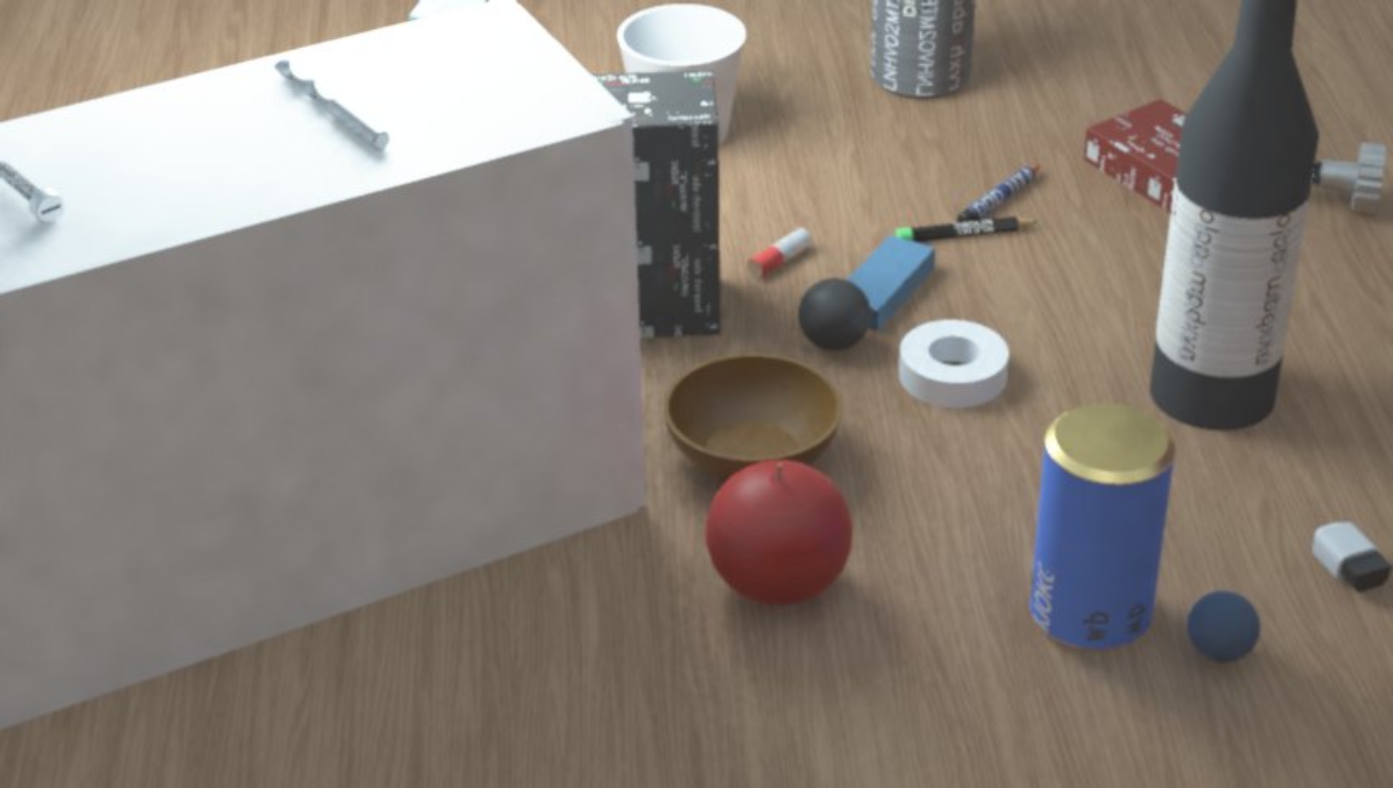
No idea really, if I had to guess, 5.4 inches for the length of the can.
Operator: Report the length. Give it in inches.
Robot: 5.2 inches.
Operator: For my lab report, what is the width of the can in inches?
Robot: 2.5 inches.
